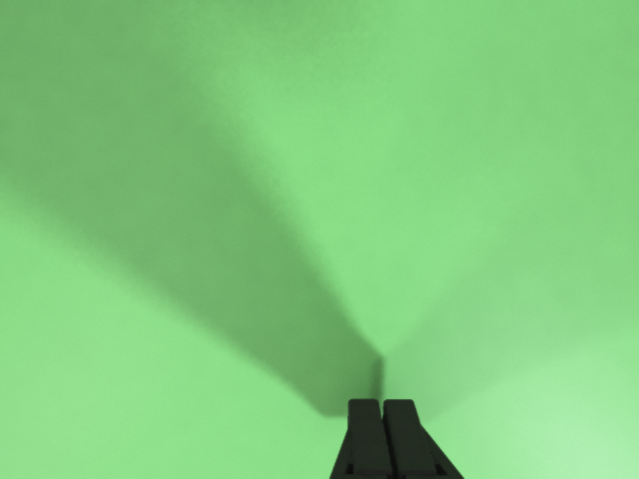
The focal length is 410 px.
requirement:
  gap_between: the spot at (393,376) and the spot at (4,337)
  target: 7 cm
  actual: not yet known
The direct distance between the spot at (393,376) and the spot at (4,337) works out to 9 cm.
